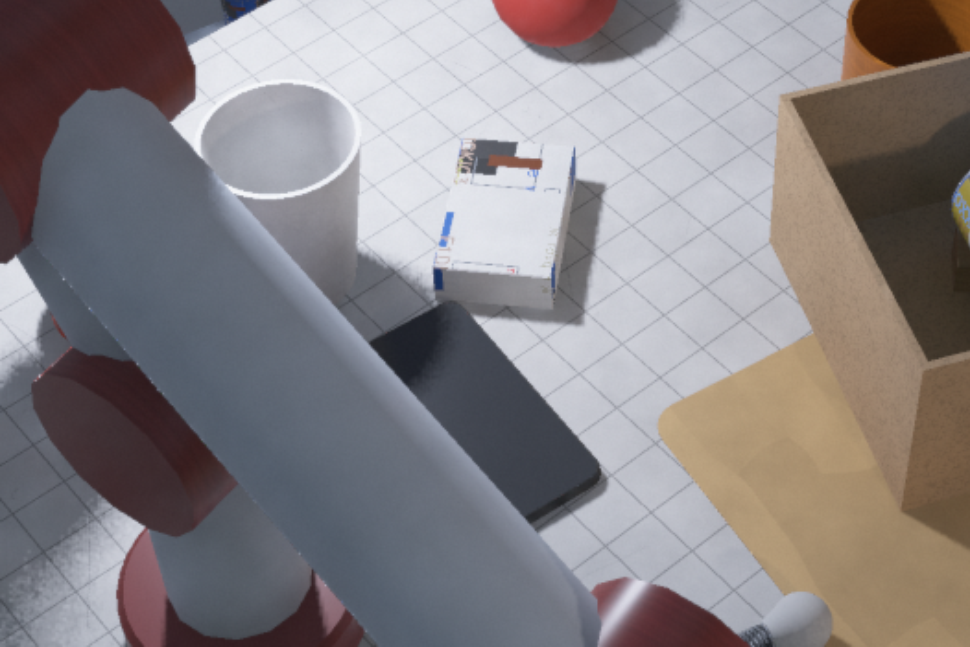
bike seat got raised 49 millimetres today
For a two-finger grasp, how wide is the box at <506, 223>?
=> roughly 71 millimetres
